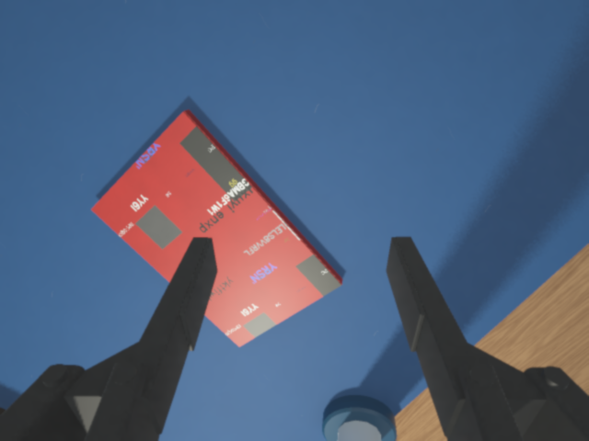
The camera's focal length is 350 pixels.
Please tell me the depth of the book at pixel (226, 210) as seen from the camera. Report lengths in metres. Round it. 0.33
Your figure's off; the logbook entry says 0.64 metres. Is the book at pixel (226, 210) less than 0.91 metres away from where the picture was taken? Yes
